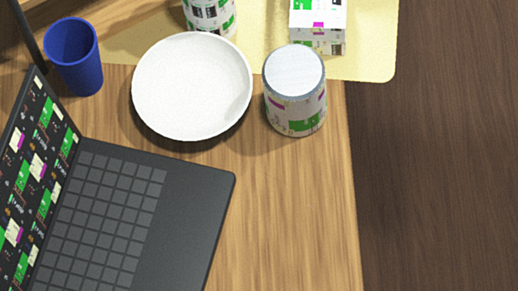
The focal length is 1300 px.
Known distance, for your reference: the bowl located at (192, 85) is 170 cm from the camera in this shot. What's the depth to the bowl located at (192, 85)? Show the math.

Distance from the camera = 170.0 cm (given)
Answer: 170.0 cm
